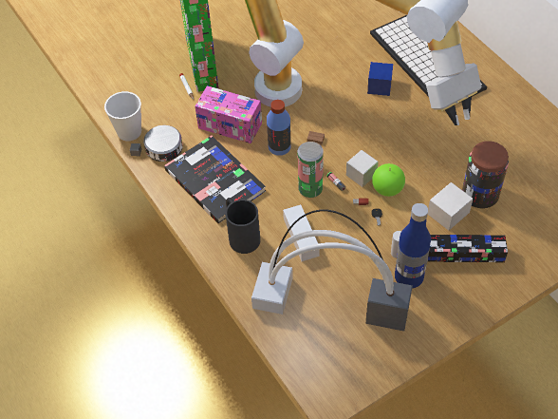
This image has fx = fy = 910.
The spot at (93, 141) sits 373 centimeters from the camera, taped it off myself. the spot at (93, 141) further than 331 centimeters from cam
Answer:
Yes.
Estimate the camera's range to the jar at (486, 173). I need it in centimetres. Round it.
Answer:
237 centimeters from the camera.
